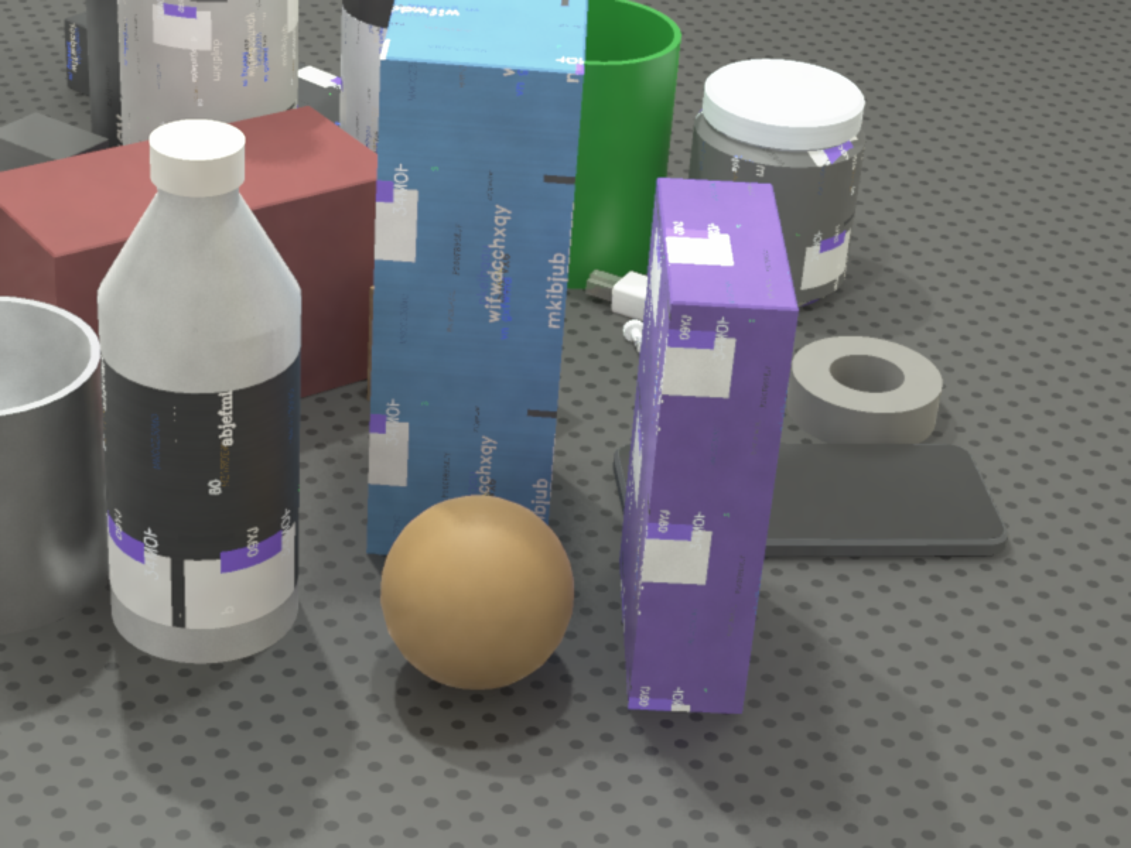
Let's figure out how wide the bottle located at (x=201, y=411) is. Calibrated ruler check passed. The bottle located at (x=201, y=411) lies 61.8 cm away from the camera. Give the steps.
Distance from the camera ≈ 61.8 cm, as given
Endpoints: (102, 391), (299, 391)
Apparent size = 299 - 102 = 197 px
Focal length ≈ 2270 px
True size = distance from the camera × apparent size / focal length = 61.8 × 197 / 2270 = 5.4 cm
